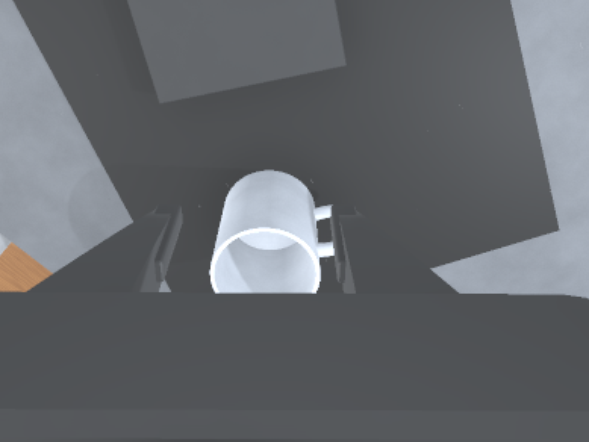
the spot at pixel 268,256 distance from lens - 497 millimetres
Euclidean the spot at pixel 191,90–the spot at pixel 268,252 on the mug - 162 millimetres
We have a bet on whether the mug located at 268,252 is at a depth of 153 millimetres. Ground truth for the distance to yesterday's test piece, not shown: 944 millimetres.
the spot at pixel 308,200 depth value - 461 millimetres
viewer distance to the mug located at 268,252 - 503 millimetres
